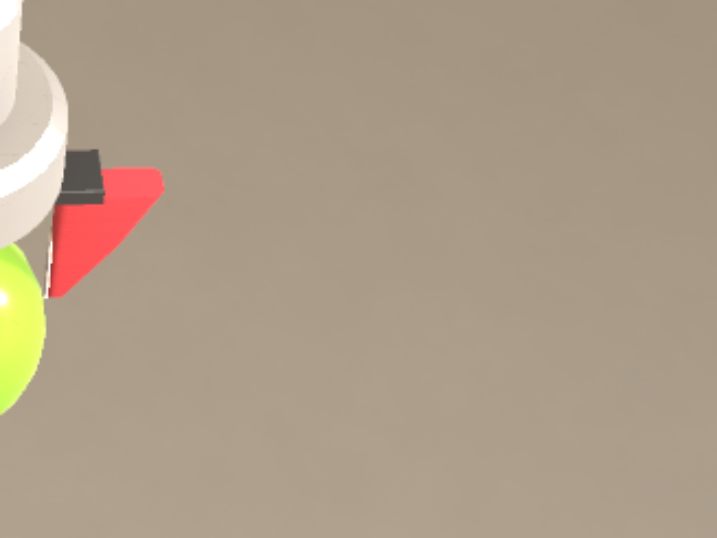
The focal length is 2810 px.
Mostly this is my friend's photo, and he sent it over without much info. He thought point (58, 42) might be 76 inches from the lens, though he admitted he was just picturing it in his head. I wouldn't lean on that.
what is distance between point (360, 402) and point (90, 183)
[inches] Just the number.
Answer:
57.3
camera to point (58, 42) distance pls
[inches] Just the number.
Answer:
95.4
